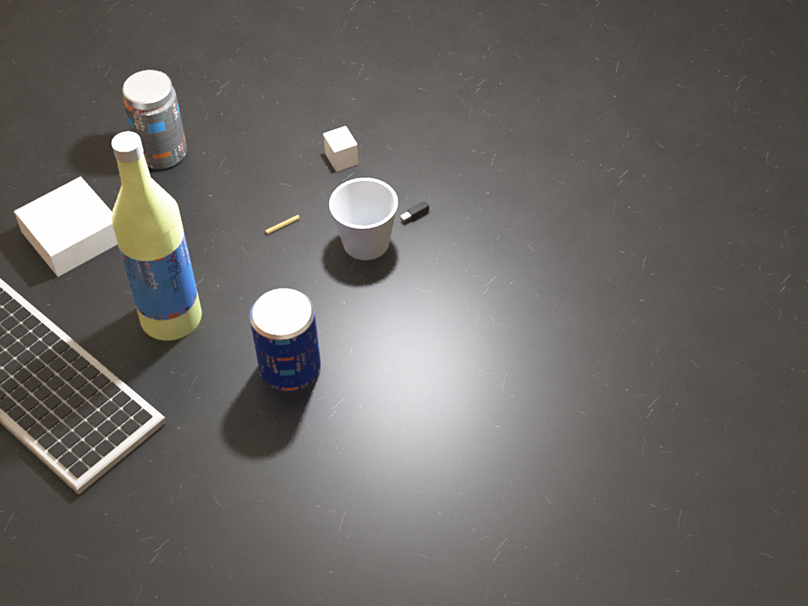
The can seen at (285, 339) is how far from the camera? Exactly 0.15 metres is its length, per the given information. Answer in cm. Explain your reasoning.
Actual span ~ 15.0 cm (your figure)
Endpoints: (278, 289), (293, 390)
Span in the image = sqrt((293 - 278)**2 + (390 - 289)**2) = 102 px
Focal length ~ 1330 px
Depth = focal length * actual span / span in the image = 1330 * 15.0 / 102 = 195.6 cm
